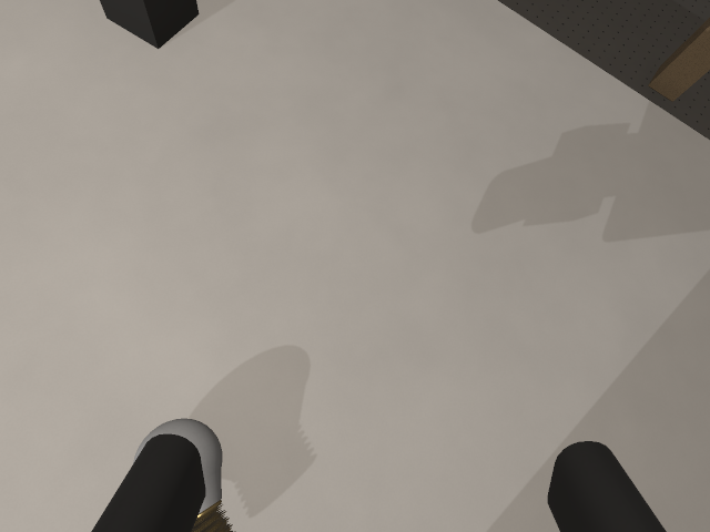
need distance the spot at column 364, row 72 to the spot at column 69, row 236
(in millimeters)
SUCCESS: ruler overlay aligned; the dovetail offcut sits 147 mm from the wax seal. 190 mm
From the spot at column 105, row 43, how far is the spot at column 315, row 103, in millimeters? 125 mm
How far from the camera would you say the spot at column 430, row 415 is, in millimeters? 208 mm
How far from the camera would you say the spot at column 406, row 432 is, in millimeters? 204 mm
